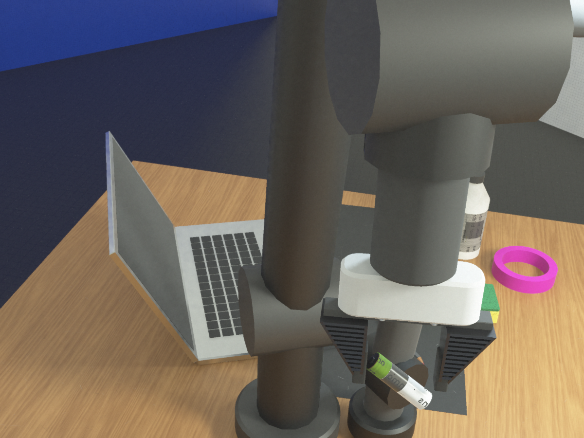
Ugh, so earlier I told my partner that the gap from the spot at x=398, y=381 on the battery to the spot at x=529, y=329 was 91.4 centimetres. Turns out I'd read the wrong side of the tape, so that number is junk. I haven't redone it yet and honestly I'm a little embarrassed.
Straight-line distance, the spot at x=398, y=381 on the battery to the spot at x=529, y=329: 67 centimetres.
